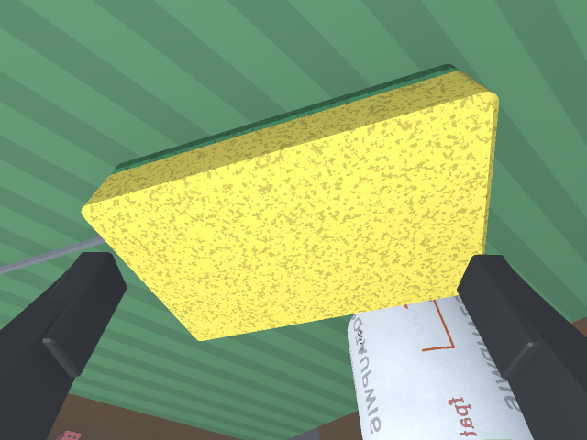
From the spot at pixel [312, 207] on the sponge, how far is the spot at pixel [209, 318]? Around 63 millimetres.
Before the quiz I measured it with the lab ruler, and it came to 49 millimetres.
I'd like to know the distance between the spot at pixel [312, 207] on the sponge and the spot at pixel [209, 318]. I get 49 millimetres.
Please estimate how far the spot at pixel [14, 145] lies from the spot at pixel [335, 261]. It comes to 85 millimetres.
